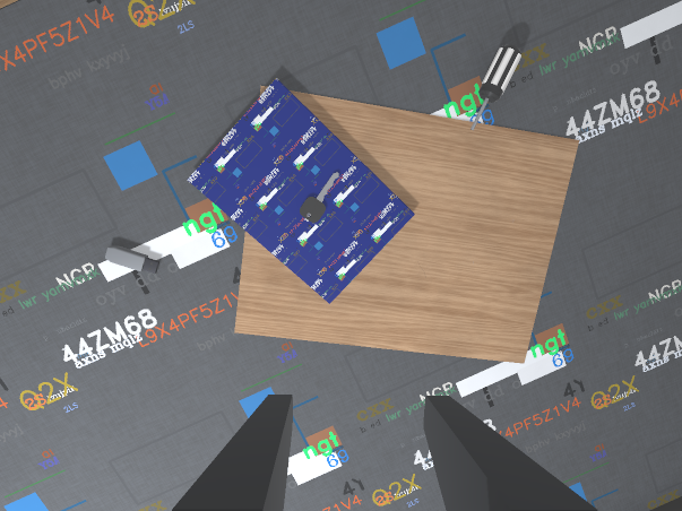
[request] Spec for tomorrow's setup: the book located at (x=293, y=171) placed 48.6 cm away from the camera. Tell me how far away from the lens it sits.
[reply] 36.1 cm
